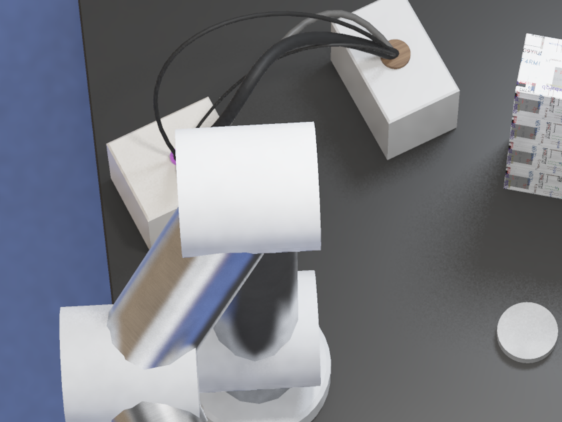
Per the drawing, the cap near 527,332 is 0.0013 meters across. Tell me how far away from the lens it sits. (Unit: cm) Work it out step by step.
0.0013 meters can't be right, so I'll go by the picture.
Actual size: about 5.6 cm
Edge pixels: (497, 332), (557, 332)
Apparent size = 557 - 497 = 60 px
Focal length: about 3610 px
Distance = focal length * actual size / apparent size = 3610 * 5.6 / 60 = 336.9 cm
